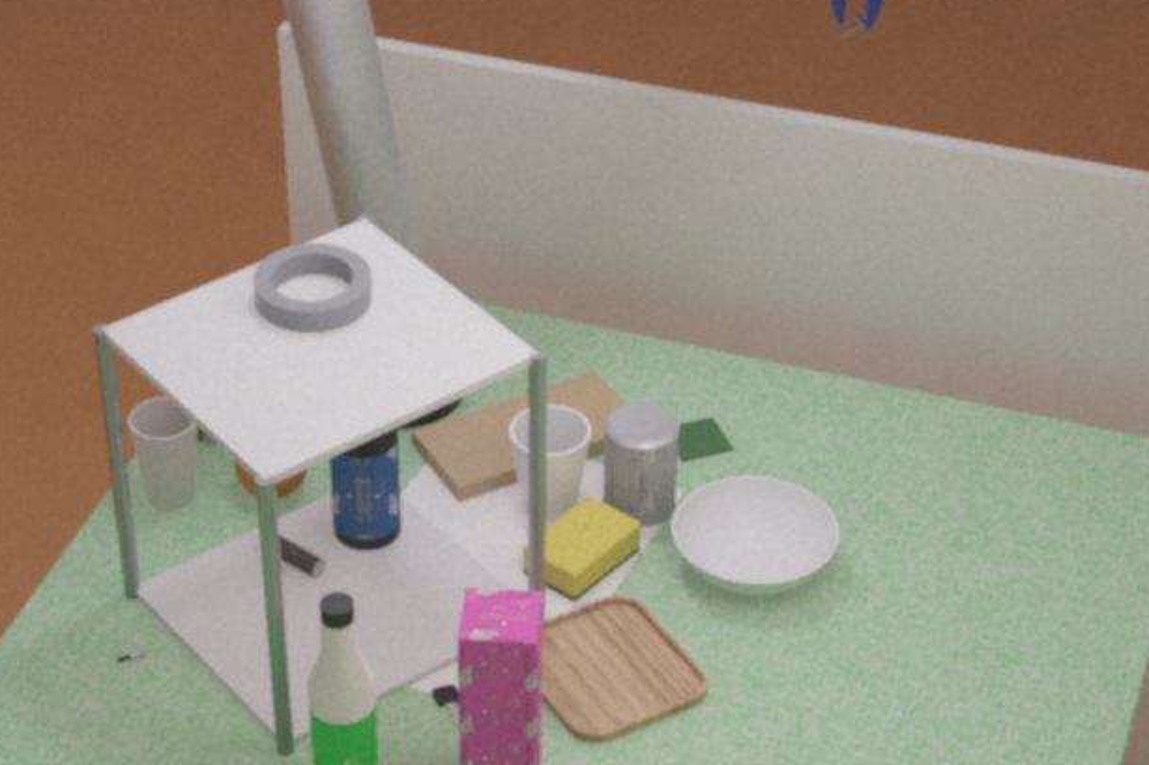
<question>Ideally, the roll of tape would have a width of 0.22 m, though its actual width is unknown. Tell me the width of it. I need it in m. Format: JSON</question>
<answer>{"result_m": 0.11}</answer>
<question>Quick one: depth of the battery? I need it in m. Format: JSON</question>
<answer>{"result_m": 2.73}</answer>
